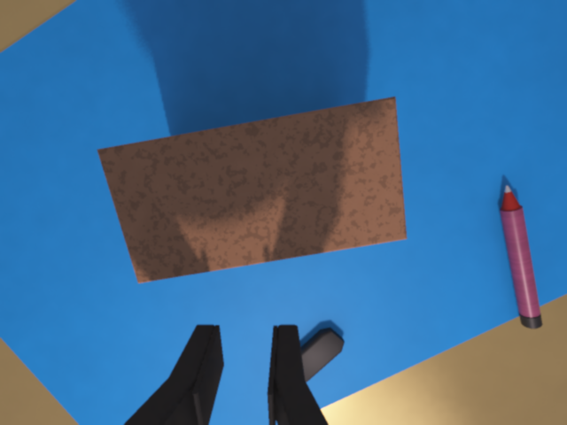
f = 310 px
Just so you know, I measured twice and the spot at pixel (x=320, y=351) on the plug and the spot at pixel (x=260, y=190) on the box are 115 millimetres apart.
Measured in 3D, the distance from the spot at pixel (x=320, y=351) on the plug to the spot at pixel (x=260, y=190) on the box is 115 millimetres.
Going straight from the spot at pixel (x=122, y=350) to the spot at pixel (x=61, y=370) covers 38 millimetres.
